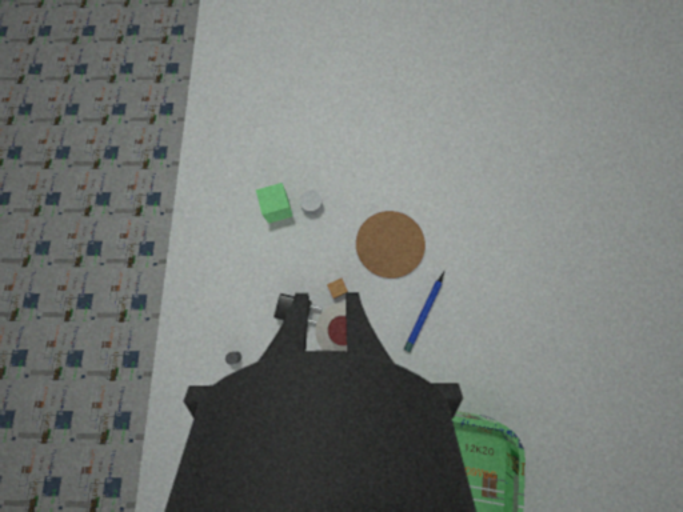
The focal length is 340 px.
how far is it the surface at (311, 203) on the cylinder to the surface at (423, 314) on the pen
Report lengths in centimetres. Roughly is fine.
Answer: ~22 cm
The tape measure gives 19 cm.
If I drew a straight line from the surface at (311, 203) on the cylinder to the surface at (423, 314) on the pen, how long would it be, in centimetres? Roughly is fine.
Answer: 19 cm
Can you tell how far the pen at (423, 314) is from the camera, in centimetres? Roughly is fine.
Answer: ~39 cm
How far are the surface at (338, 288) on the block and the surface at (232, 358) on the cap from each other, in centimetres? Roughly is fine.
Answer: ~14 cm
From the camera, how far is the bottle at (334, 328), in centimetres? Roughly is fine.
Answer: ~28 cm
